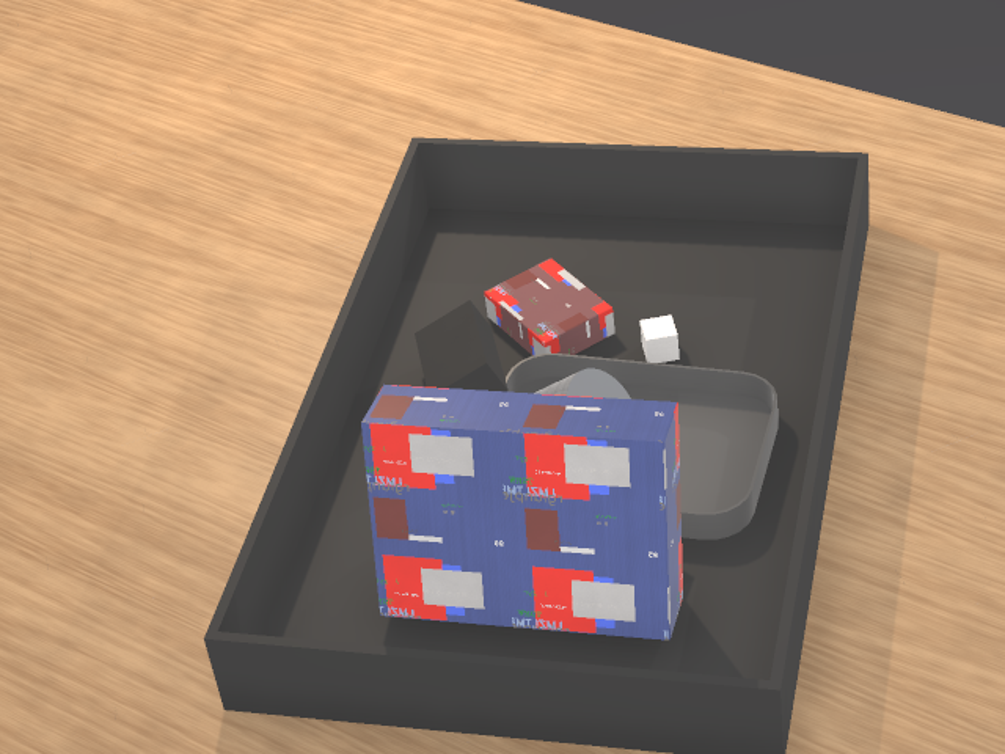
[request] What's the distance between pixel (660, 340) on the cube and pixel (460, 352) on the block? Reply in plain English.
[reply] Straight line: 0.16 meters.
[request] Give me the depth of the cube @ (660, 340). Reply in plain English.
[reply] 1.84 meters, roughly.
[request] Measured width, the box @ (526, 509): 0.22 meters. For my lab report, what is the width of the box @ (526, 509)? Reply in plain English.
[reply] 0.22 meters wide.
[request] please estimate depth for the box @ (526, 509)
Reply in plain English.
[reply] That's 1.59 meters.
